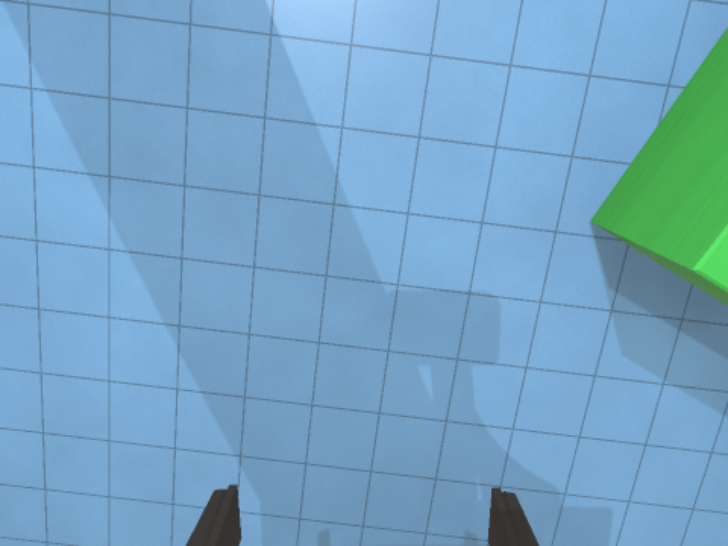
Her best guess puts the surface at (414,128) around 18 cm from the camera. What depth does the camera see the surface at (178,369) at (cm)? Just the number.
21
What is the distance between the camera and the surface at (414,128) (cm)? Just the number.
19
